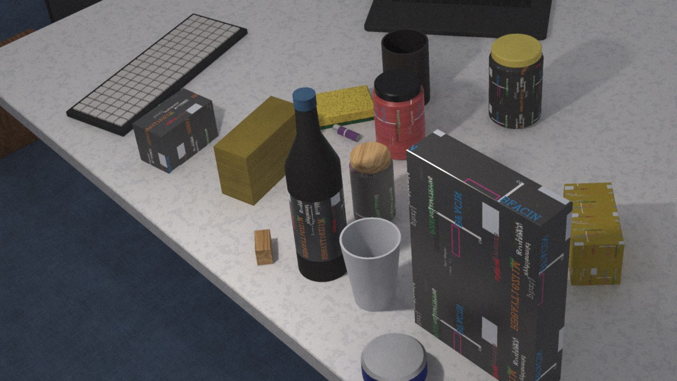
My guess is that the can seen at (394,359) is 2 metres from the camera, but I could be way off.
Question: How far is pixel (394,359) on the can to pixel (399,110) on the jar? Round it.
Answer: Roughly 0.5 metres.

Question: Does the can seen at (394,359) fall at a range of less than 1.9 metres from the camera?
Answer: yes

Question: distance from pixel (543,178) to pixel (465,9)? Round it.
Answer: They're about 0.5 metres apart.

